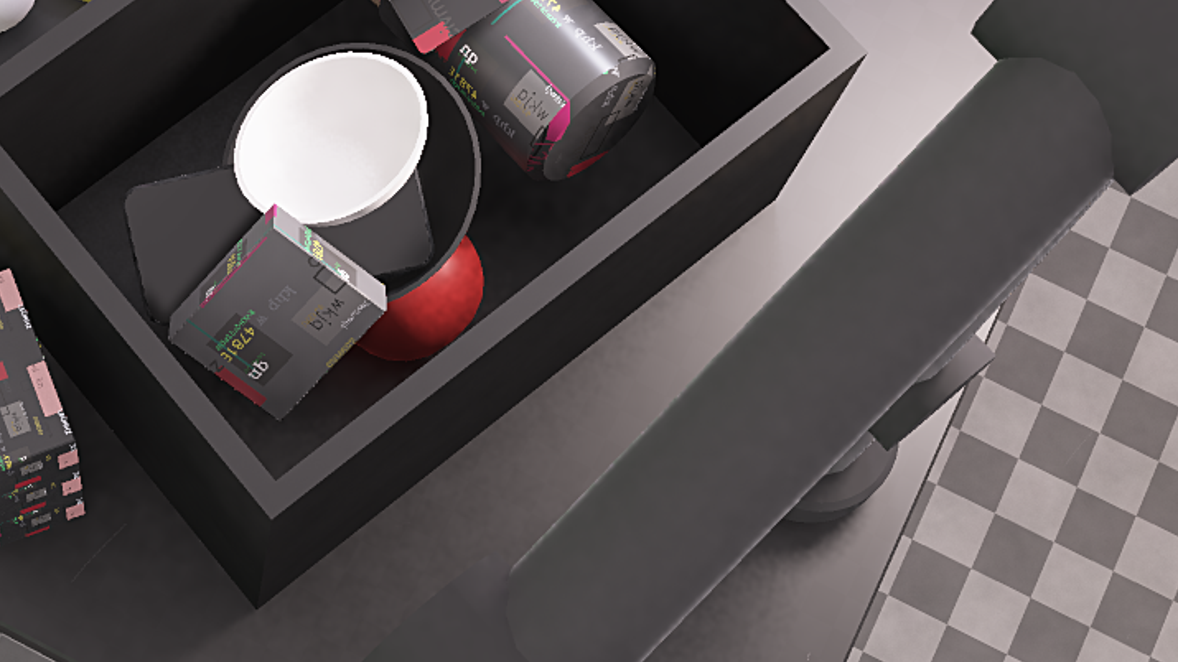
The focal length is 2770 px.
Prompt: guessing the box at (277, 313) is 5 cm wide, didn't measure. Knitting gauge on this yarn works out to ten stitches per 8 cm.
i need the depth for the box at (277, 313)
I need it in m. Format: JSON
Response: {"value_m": 1.37}

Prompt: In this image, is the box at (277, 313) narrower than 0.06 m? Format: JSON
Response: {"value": false}

